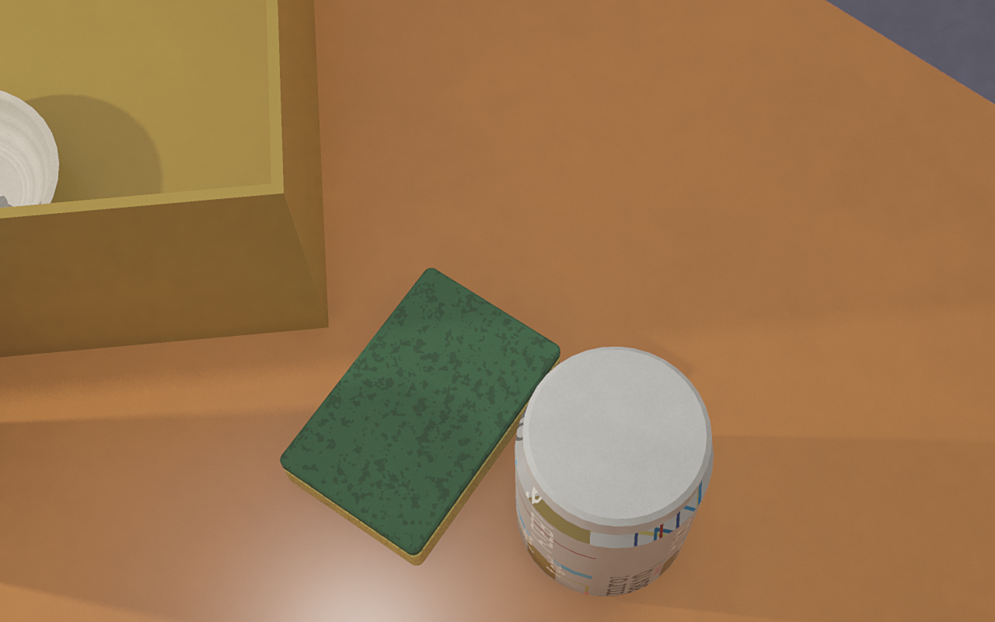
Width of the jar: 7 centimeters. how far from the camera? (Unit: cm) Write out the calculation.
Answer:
Physical size = 7.0 cm (your figure)
Endpoints: (515, 471), (711, 471)
Size in the image = 711 - 515 = 196 px
Focal length ≈ 1380 px
Distance = focal length × physical size / size in the image = 1380 × 7.0 / 196 = 49.3 cm
